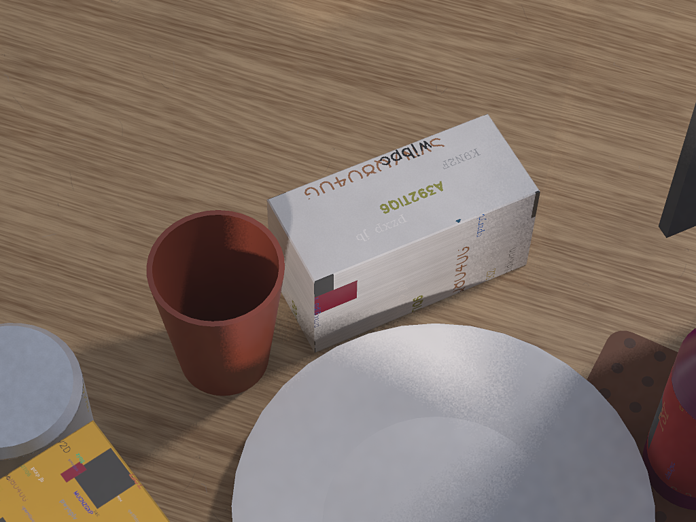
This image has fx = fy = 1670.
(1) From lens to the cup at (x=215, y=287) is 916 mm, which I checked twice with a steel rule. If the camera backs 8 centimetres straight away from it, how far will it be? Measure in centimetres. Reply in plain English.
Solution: That would be 99.6 centimetres.
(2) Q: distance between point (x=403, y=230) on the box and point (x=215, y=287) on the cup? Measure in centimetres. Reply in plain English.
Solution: It comes to 11.1 centimetres.
